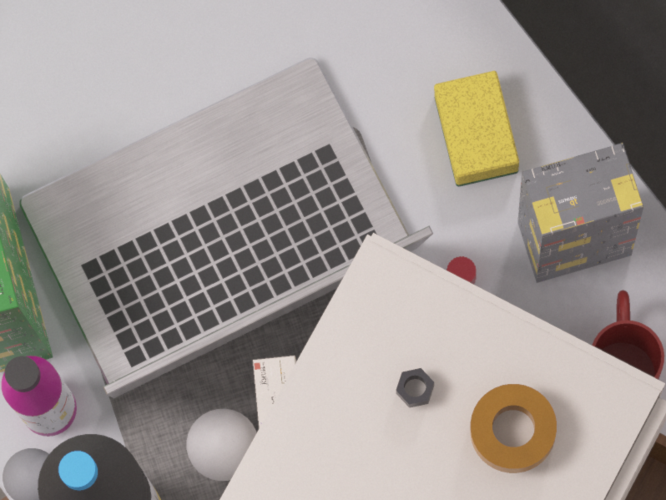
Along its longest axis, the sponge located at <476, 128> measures 10 centimeters.
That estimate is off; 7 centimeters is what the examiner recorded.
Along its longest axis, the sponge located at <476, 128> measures 7 centimeters.
